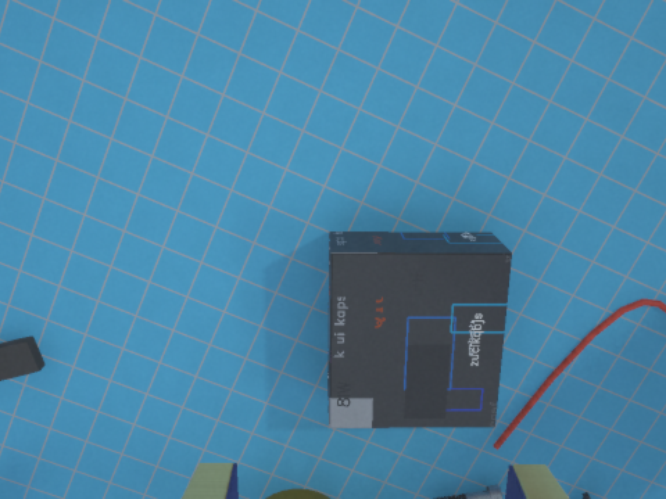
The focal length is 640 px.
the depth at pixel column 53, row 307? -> It's 0.318 meters away.
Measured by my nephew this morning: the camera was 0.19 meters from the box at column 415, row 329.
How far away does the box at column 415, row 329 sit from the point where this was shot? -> That's given as 0.19 meters.
